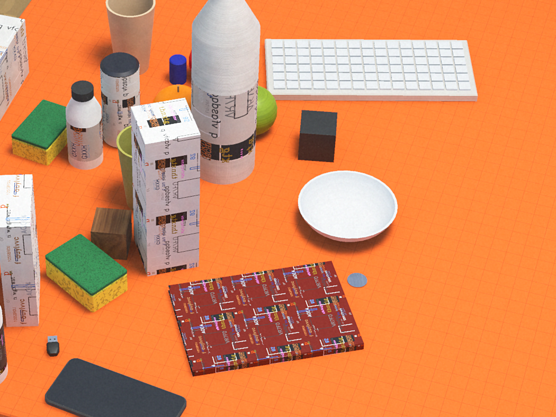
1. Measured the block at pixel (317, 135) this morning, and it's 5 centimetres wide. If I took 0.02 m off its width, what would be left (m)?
0.03 m
